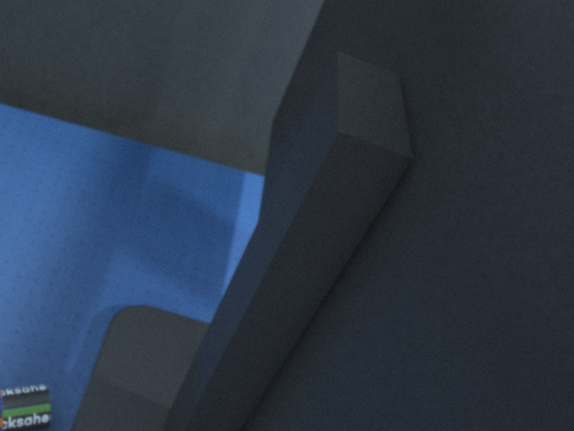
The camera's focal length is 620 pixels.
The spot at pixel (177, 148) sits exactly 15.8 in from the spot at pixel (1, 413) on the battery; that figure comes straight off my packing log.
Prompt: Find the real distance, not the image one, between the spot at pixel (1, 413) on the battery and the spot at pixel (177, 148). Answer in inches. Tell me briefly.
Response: 15.8 in, going by the figure you gave.

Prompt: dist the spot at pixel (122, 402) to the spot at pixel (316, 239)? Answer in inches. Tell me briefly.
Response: I get 9.7 in.

